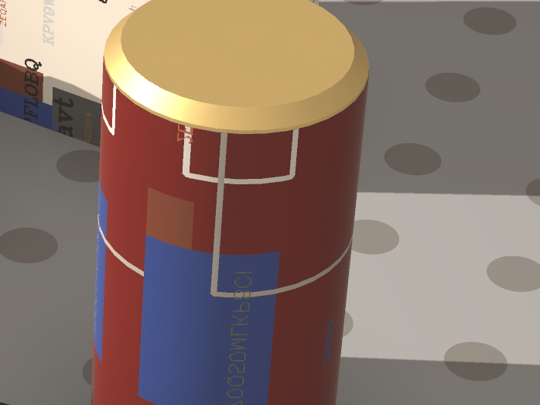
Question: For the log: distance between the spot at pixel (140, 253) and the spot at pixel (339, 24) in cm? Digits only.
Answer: 7.6

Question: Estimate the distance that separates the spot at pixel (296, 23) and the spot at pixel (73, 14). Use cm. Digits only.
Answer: 16.1

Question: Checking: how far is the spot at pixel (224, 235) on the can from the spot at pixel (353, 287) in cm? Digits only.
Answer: 13.9

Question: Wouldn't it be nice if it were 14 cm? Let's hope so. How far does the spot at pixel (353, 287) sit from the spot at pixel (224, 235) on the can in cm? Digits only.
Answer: 13.9

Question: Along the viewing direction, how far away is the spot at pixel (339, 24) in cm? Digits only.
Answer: 70.3

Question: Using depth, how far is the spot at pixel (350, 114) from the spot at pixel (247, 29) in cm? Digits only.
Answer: 3.6

